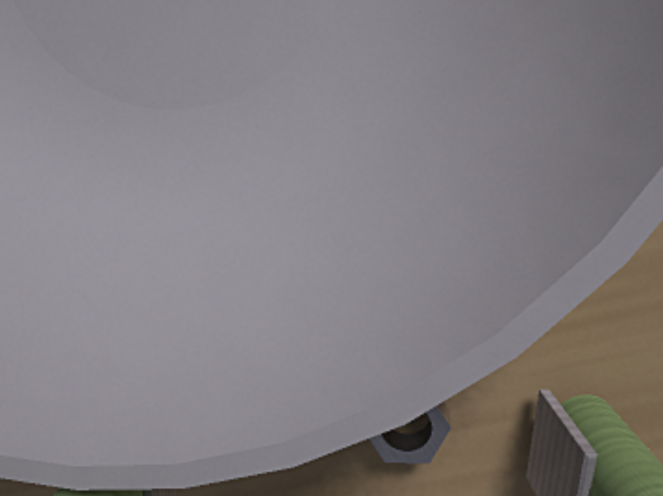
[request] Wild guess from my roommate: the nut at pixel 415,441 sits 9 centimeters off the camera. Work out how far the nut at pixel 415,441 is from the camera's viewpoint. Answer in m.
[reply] Around 0.109m
